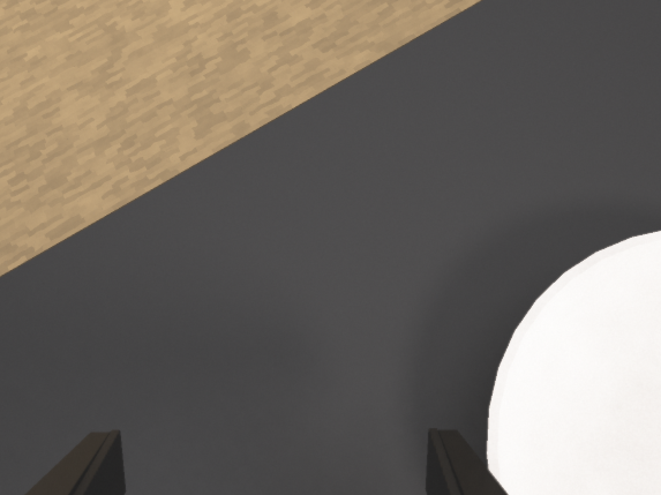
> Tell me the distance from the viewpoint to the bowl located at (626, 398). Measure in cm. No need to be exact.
20 cm
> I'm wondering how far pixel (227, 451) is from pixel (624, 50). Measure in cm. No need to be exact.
23 cm
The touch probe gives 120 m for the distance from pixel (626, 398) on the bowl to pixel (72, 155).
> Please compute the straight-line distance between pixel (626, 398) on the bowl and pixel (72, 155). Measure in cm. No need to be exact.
That 120 m doesn't fit this picture. I'd estimate 119 cm.
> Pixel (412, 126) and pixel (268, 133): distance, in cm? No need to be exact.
6 cm
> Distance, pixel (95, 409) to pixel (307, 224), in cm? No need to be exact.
11 cm
